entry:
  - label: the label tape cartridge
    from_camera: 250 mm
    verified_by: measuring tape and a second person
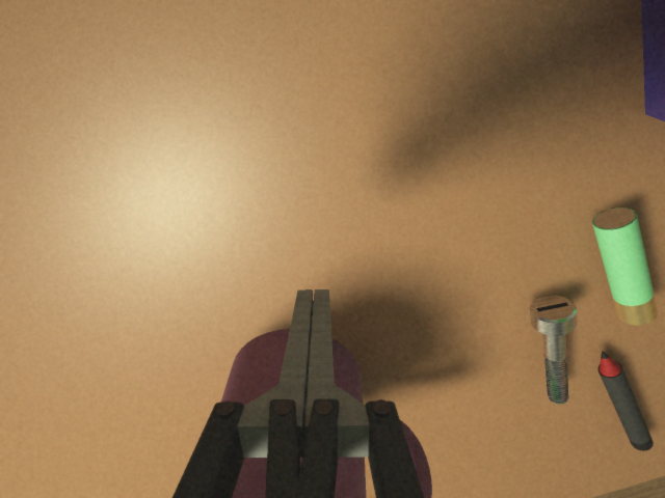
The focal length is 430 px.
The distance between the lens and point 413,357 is 269 mm.
